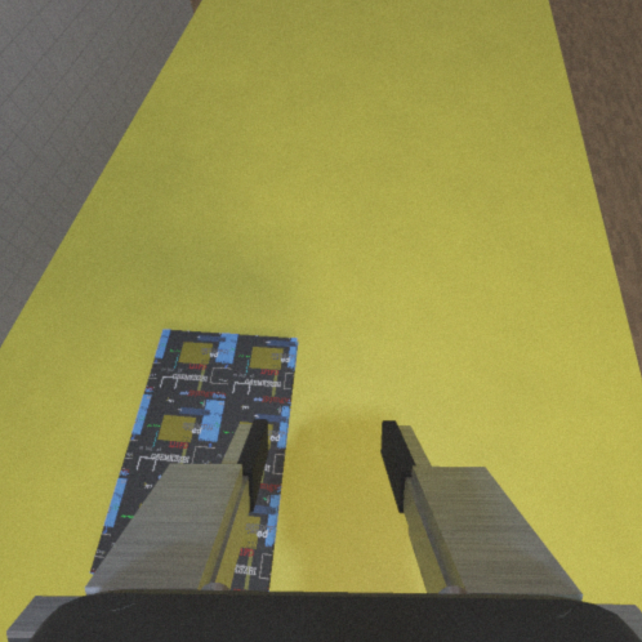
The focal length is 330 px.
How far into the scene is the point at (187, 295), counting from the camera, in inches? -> 12.2 inches
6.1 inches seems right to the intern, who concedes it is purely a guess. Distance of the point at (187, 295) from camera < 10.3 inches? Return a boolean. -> false
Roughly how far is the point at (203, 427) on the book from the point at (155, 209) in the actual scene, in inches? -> 9.7 inches
